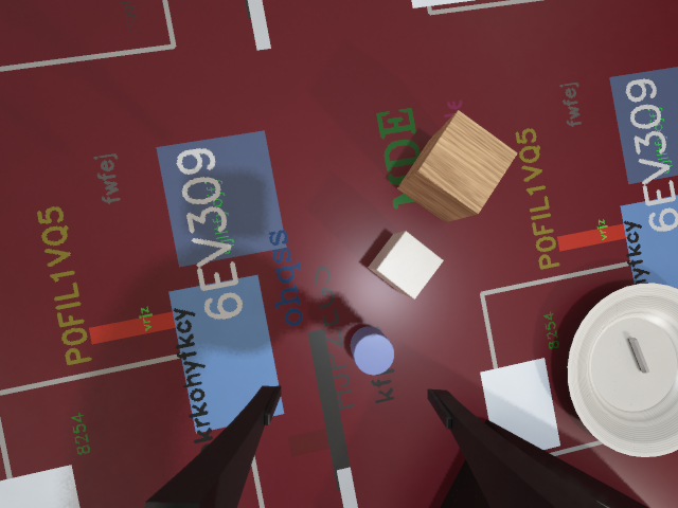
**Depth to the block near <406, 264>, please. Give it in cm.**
20

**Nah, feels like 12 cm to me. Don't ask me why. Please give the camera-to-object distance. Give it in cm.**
20

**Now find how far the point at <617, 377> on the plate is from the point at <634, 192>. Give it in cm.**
16.1

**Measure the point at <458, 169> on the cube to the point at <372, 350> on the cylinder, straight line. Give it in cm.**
13.9

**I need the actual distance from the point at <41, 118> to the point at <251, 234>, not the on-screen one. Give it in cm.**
17.9

